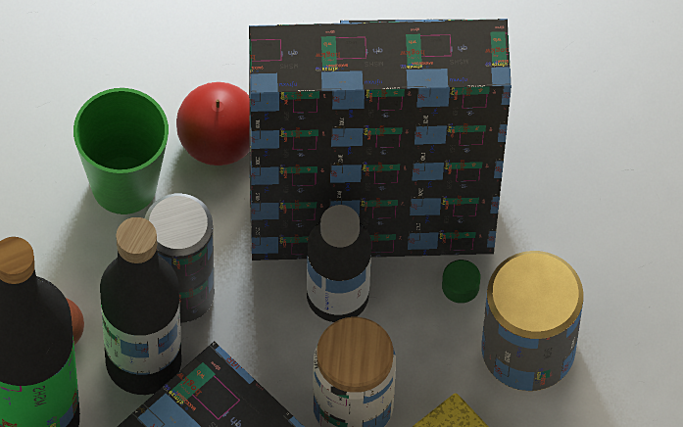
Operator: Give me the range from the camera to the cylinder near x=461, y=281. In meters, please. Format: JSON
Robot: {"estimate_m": 3.73}
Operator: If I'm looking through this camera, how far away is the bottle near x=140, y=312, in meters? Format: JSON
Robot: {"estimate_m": 3.57}
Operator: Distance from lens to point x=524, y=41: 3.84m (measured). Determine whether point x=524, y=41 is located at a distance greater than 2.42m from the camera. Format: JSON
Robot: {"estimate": true}
